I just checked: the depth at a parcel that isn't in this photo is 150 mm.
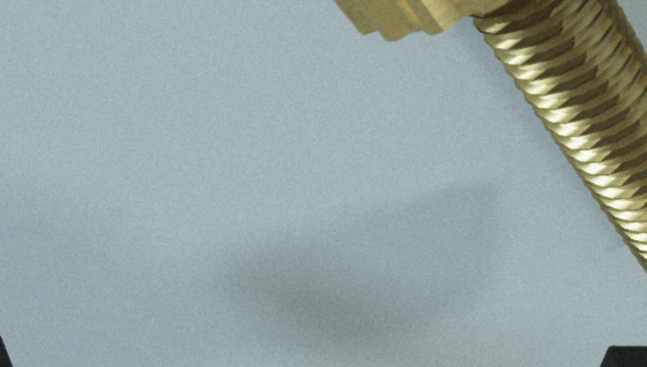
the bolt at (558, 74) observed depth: 94 mm
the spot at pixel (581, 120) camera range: 98 mm
